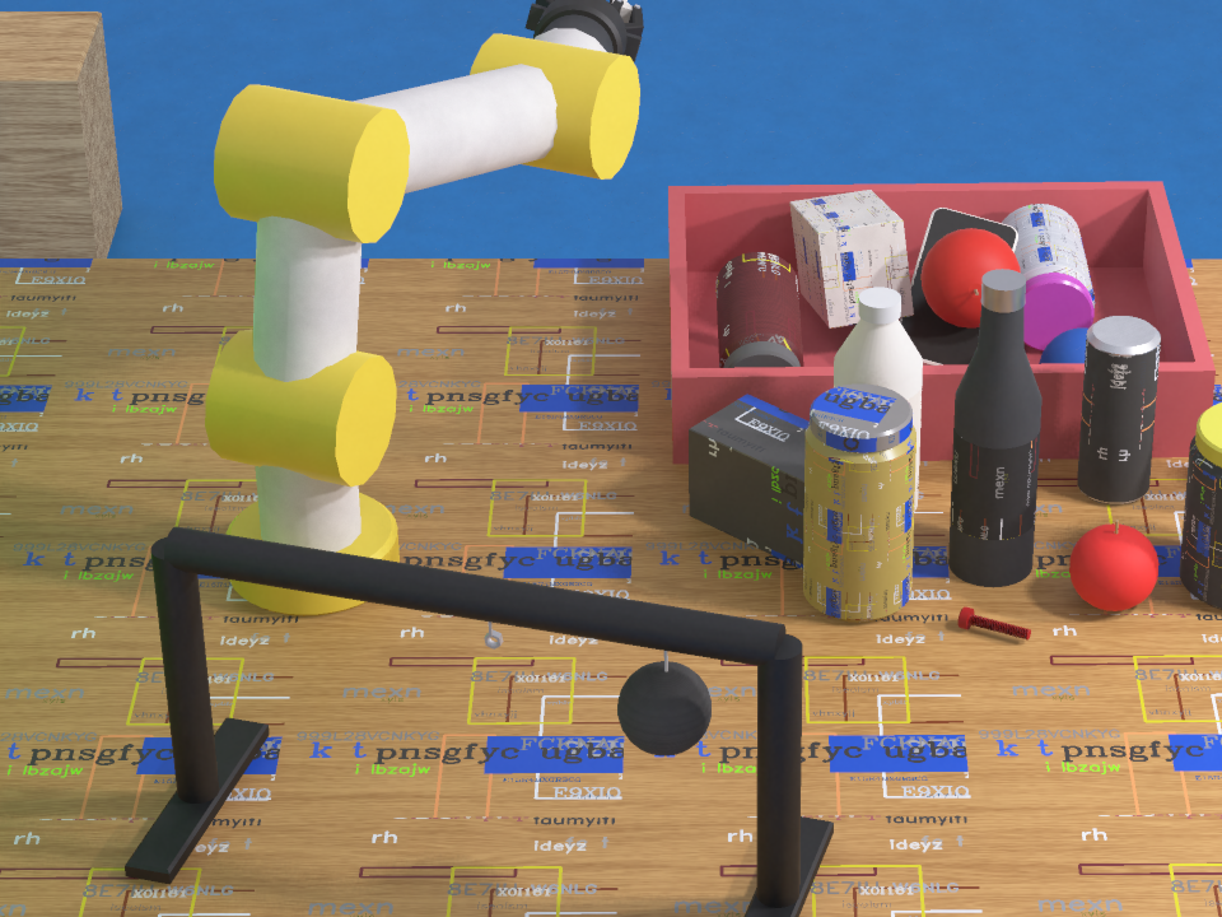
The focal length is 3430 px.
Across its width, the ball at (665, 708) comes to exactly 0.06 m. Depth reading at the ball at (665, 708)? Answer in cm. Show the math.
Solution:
Actual size = 6.0 cm (given)
Opposite edges: (618, 708), (710, 708)
Apparent size = 710 − 618 = 92 px
Depth = focal length × actual size ÷ apparent size = 3430 × 6.0 ÷ 92 = 223.7 cm
